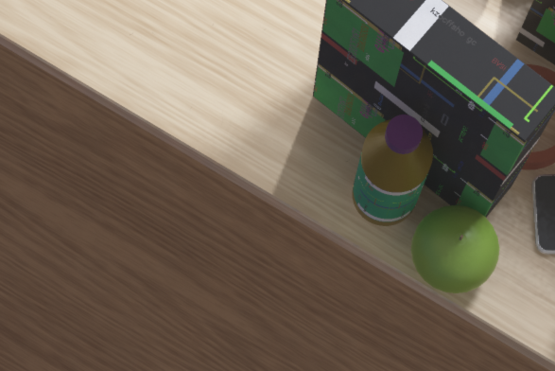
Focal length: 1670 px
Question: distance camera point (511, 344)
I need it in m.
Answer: 1.53m.

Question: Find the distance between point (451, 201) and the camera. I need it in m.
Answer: 1.53m.

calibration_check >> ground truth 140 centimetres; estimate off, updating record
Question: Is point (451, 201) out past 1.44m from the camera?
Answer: No.

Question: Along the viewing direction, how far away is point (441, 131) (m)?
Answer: 1.28m.

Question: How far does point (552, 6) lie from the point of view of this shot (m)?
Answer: 1.35m.

